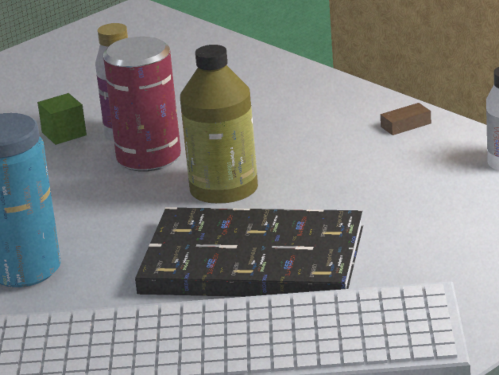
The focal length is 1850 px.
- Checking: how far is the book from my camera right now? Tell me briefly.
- Estimated at 1.67 m.
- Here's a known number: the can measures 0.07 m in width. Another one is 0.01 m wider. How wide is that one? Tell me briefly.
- That comes to 0.08 m.
